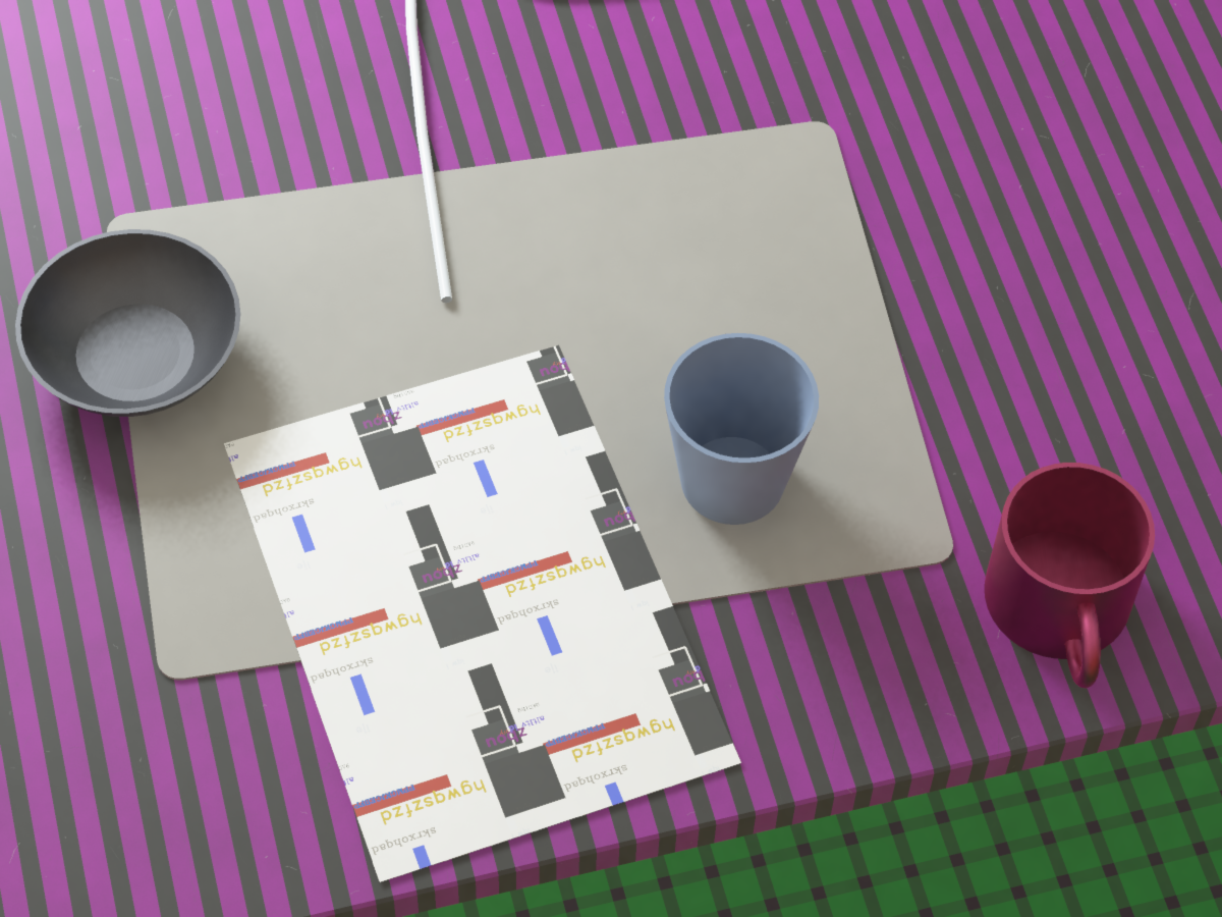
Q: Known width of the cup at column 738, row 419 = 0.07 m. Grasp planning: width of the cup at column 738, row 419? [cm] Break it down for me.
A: Physical size = 7.0 cm (given)
No estimate is needed, so the answer is 7.0 cm.
